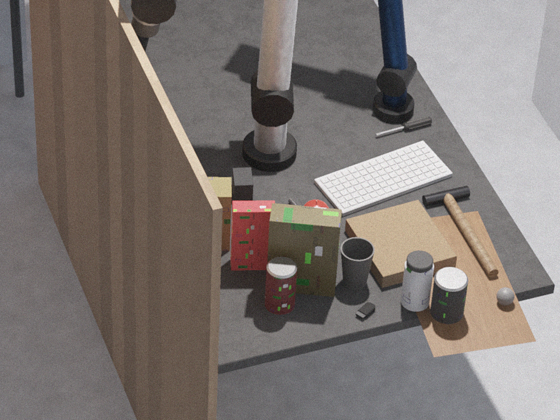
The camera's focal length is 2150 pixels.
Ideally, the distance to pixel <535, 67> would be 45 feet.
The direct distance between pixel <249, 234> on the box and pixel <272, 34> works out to 1.5 feet.
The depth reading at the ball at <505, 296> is 15.5 feet.
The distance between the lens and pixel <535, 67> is 21.4 feet.
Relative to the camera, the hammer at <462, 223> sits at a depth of 16.1 feet.
